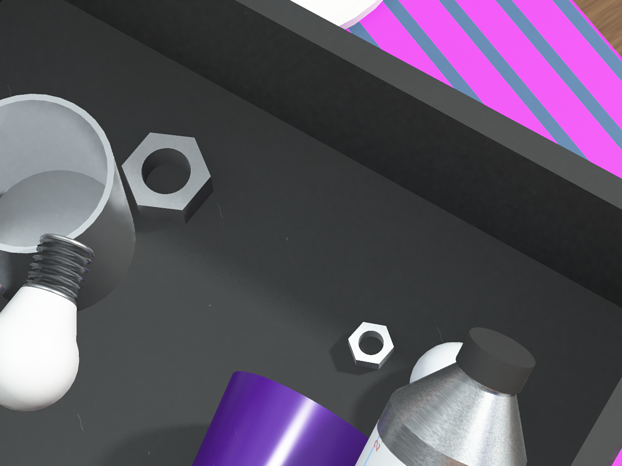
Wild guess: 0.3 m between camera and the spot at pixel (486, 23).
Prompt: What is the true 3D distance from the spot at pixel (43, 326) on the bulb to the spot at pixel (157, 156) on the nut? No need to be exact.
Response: Approximately 0.17 m.

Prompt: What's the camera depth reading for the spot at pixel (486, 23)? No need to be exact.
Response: The camera is 1.06 m from the spot at pixel (486, 23).

